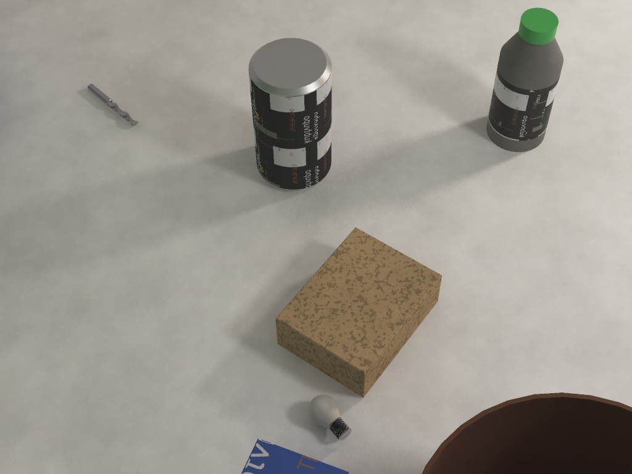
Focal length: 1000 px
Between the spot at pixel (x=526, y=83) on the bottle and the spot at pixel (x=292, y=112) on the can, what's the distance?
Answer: around 7.8 inches
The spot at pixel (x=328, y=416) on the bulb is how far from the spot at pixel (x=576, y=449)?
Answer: around 6.8 inches
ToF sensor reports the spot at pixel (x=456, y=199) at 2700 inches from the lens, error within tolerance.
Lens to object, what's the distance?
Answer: About 33.8 inches, going by the photo. Is 2700 inches a typo?
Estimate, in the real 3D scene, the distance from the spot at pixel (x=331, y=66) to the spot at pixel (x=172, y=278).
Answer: around 8.4 inches
